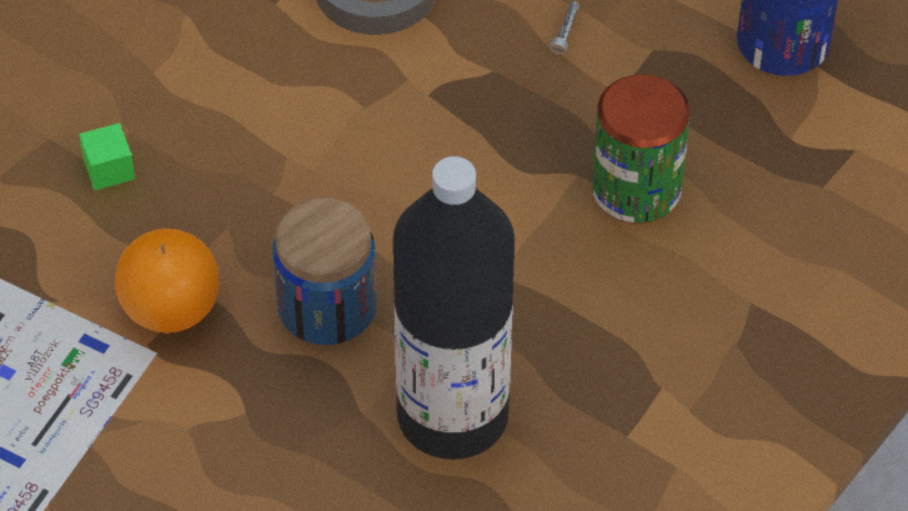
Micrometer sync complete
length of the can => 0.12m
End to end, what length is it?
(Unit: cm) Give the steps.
Real size ≈ 12.0 cm (from the question)
There's nothing to calculate: the length is 12.0 cm.
